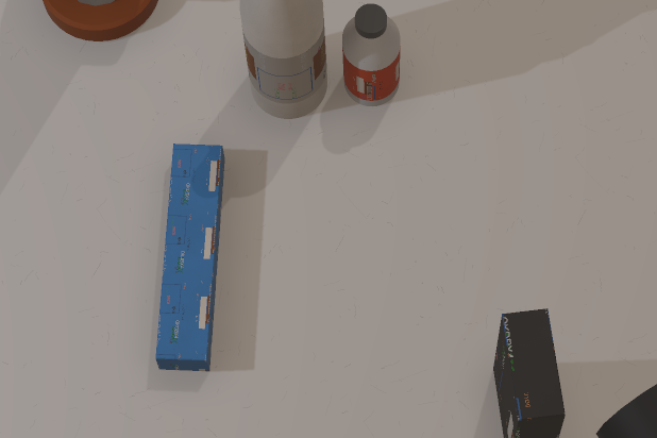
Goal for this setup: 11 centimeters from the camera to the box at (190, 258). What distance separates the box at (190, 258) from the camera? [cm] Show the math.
Physical size ≈ 21.2 cm
Opposite edges: (182, 369), (198, 145)
Size in pixels = √((198 − 182)² + (369 − 145)²) = 225 px
Focal length ≈ 2220 px
Depth = focal length × physical size ÷ size in pixels = 2220 × 21.2 ÷ 225 = 209.2 cm
